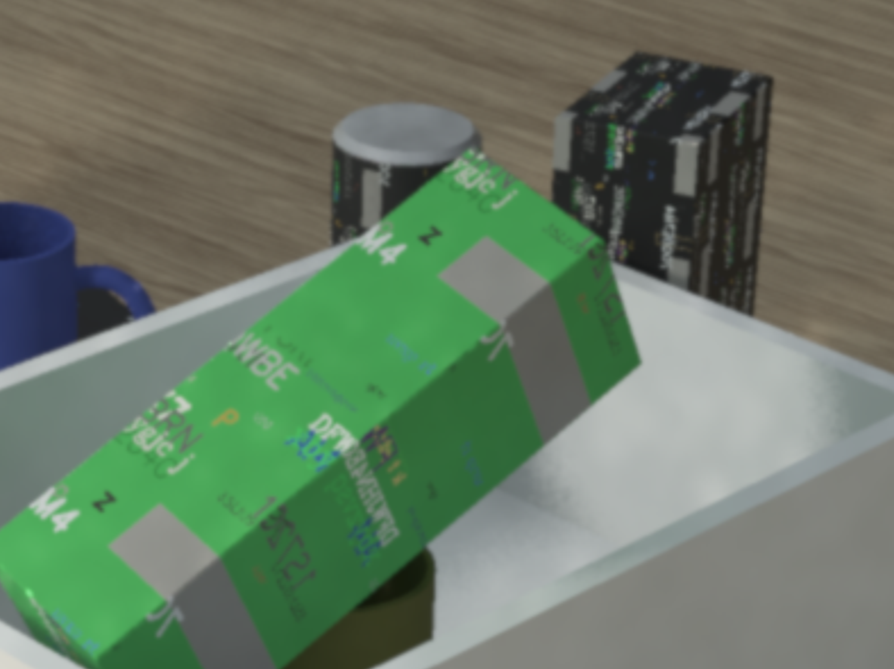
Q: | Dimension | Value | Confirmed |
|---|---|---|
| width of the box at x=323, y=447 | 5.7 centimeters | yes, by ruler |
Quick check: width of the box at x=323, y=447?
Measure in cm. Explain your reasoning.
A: Actual size = 5.7 cm (given)
No estimate is needed, so the answer is 5.7 cm.
